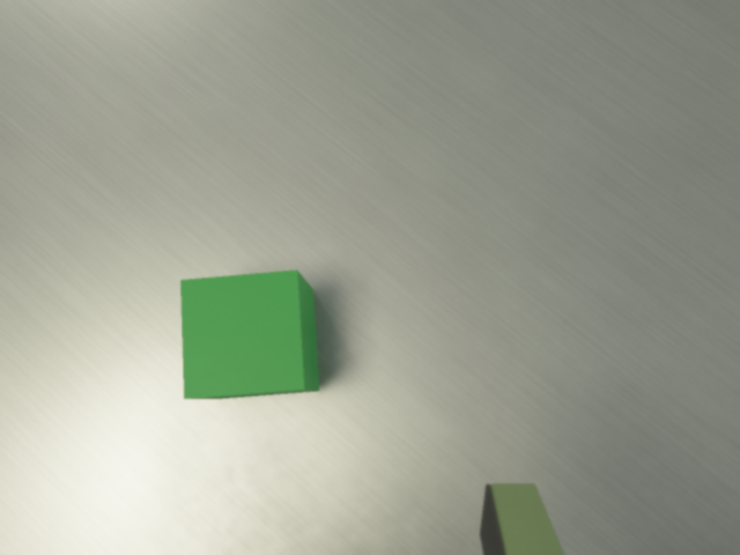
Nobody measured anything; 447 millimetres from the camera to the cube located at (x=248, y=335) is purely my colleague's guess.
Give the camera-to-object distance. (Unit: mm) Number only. 164
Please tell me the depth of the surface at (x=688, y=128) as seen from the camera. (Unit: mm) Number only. 197
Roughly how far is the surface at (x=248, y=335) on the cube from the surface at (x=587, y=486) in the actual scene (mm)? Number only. 97
